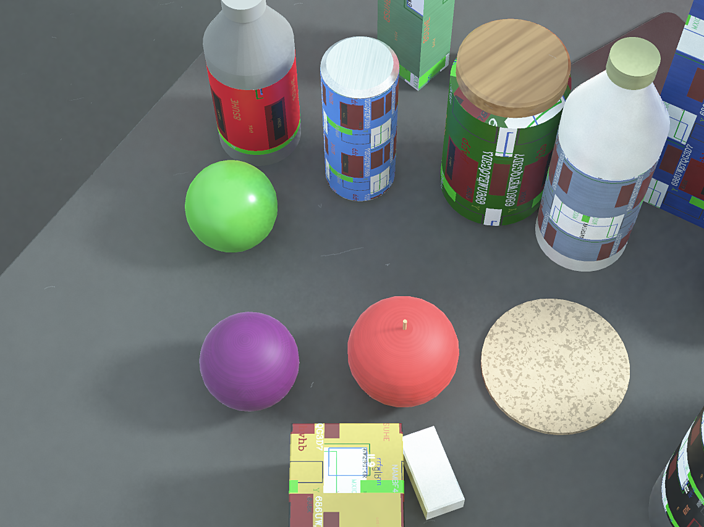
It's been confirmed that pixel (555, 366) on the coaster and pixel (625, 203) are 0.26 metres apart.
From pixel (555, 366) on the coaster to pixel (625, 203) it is 0.26 metres.
